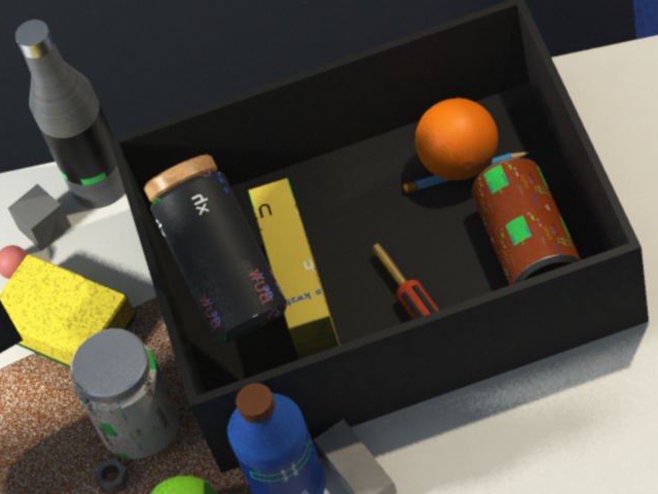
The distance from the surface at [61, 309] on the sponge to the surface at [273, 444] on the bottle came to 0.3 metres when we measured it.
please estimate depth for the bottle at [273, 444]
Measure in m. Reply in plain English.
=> Relative to the camera, the bottle at [273, 444] sits at a depth of 1.7 metres.
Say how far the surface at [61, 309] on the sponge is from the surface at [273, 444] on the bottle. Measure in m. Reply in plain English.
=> Straight-line distance, the surface at [61, 309] on the sponge to the surface at [273, 444] on the bottle: 0.3 metres.
